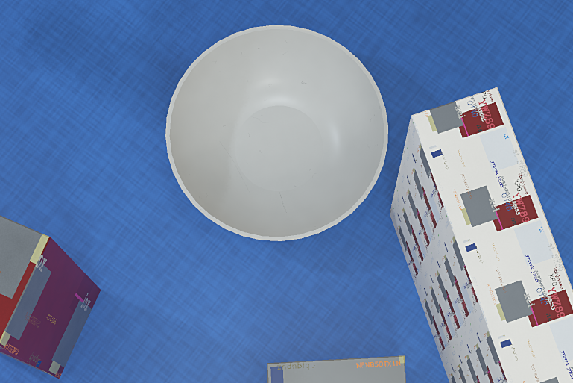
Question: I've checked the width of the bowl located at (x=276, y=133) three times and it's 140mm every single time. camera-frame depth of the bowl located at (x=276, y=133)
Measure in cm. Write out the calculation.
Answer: Physical size ~ 14.0 cm (as stated)
Opposite edges: (165, 133), (387, 133)
Apparent size = 387 - 165 = 222 px
Focal length ~ 1450 px
Distance = focal length * physical size / apparent size = 1450 * 14.0 / 222 = 91.4 cm
